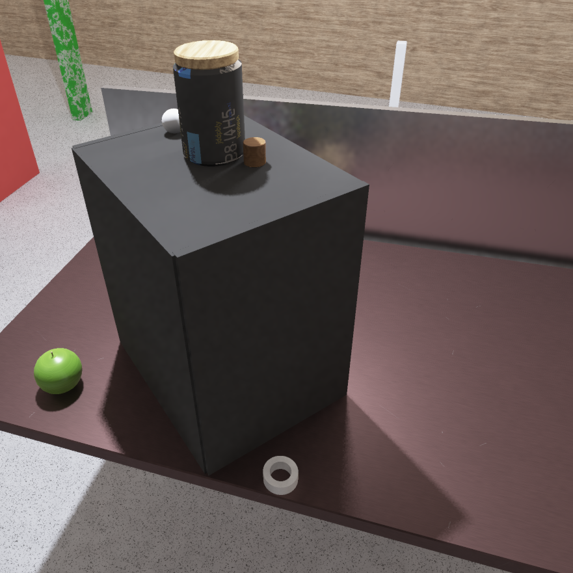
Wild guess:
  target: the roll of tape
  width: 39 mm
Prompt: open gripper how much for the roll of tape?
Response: About 49 mm across.

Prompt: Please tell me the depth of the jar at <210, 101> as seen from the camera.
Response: Roughly 678 mm.

